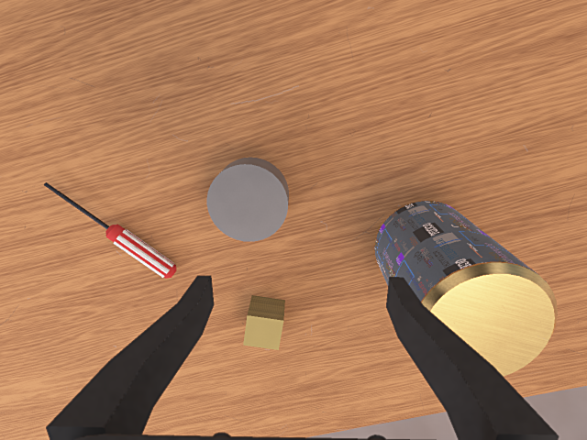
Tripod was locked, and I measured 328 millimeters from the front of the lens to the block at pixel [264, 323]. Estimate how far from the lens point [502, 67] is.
about 281 millimeters
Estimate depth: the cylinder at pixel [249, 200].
about 291 millimeters
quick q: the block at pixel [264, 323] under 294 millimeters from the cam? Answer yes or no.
no
